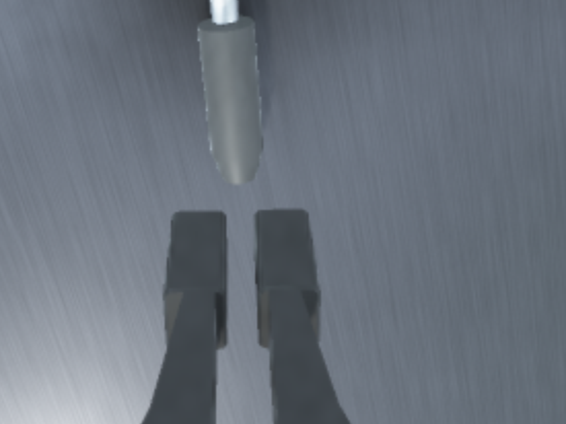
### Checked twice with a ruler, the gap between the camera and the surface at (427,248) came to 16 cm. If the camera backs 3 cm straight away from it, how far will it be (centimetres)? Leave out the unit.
19

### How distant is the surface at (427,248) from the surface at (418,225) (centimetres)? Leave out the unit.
0.5

